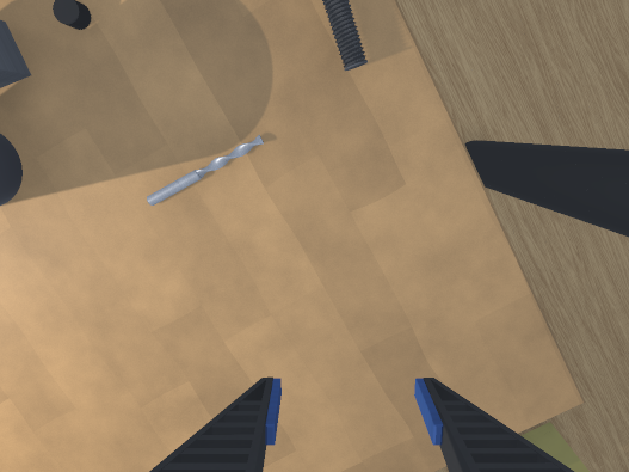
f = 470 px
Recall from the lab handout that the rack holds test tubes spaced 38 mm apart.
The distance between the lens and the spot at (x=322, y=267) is 337 mm.
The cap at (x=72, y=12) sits 288 mm from the camera.
